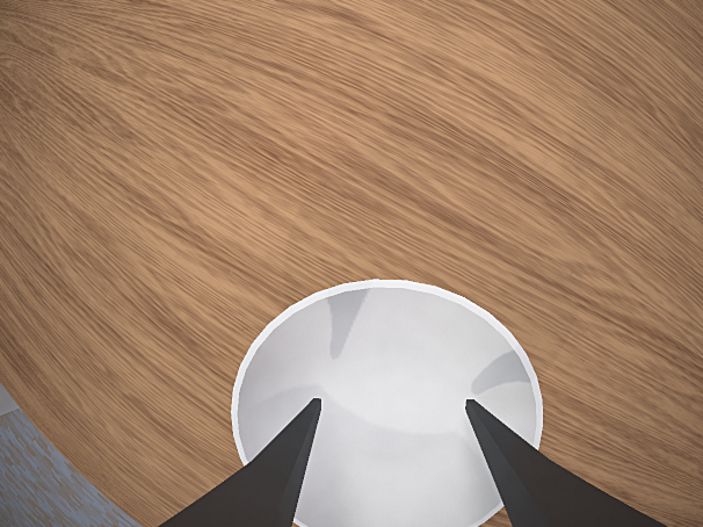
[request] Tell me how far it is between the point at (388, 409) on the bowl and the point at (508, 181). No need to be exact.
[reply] 12 cm
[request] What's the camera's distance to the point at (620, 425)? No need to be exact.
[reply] 16 cm
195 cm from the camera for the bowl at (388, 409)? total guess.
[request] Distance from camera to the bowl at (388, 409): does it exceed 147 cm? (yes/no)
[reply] No
